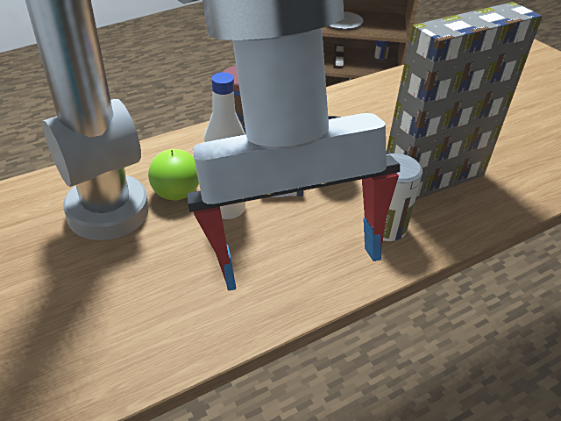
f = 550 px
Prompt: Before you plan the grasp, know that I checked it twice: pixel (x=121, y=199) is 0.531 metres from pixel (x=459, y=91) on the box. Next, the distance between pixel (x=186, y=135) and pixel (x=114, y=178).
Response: 0.278 metres

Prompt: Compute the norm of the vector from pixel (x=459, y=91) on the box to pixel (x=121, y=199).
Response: 0.531 metres

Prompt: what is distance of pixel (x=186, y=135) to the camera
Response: 1.062 metres

